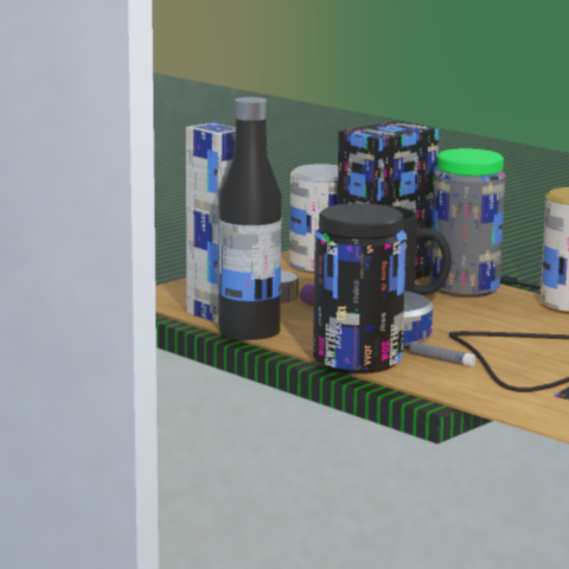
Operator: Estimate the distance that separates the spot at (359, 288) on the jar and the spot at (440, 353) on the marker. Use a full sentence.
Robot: Going straight from the spot at (359, 288) on the jar to the spot at (440, 353) on the marker covers 0.12 metres.
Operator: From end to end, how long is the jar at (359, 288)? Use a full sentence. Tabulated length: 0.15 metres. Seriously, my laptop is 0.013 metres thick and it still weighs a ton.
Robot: The span of the jar at (359, 288) along its longest direction is 0.15 metres.
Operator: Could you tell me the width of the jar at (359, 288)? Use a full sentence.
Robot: The jar at (359, 288) measures 0.08 metres across.
